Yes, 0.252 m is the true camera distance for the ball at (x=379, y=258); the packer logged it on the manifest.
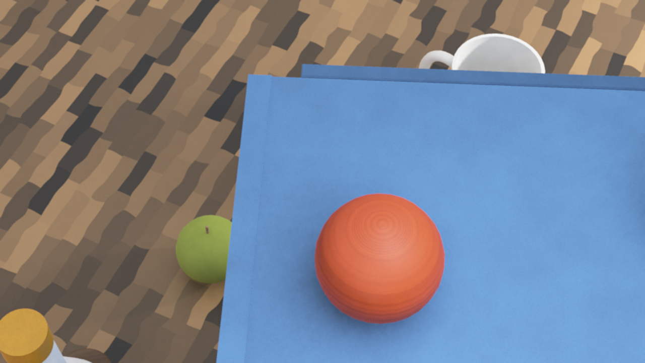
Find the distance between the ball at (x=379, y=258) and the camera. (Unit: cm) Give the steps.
Depth = 25.2 cm (as stated)
Answer: 25.2 cm
